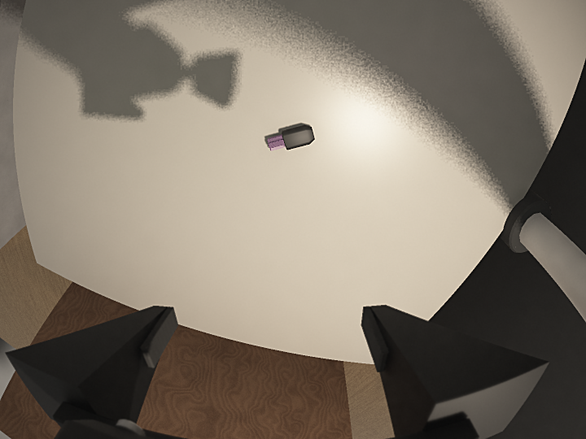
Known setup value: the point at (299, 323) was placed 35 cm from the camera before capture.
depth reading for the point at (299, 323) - 35 cm
